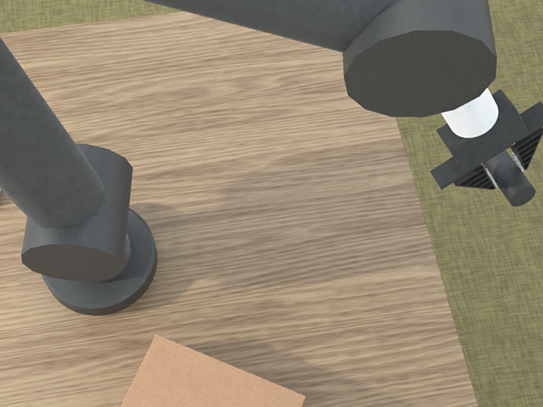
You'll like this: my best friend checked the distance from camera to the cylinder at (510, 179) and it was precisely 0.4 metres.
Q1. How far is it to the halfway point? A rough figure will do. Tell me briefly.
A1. It works out to 0.2 metres.

